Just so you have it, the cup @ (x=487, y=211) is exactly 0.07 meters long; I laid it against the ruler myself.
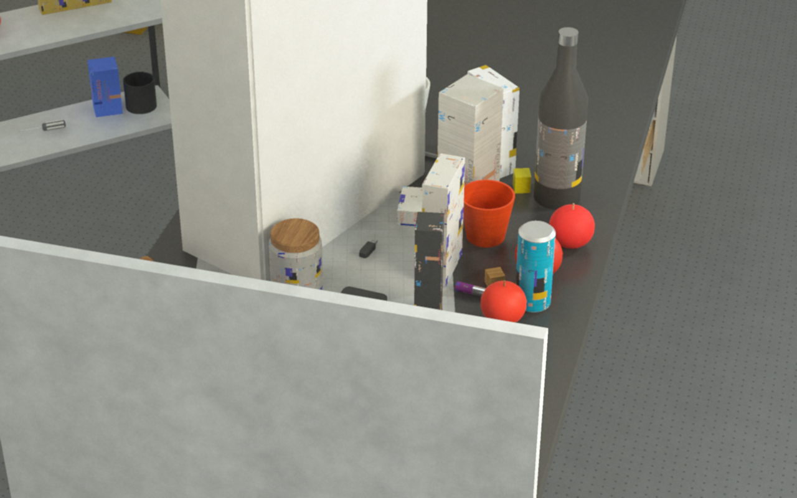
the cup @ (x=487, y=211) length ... 0.07 meters
